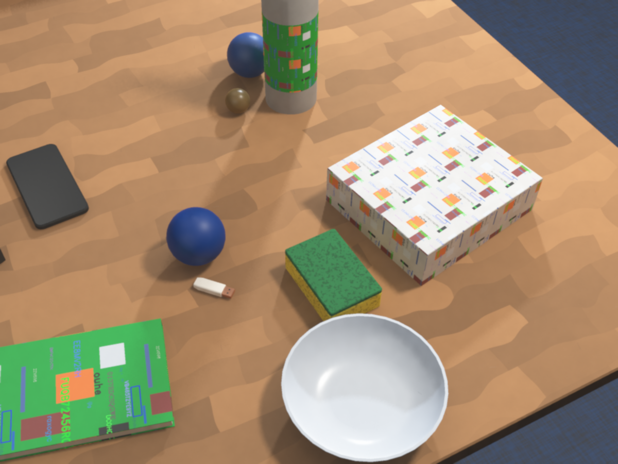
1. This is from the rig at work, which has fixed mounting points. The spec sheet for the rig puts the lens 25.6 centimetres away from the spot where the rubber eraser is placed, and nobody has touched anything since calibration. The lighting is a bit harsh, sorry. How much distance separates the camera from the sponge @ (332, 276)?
86.6 centimetres
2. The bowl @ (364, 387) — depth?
80.7 centimetres
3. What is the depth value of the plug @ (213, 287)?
88.6 centimetres
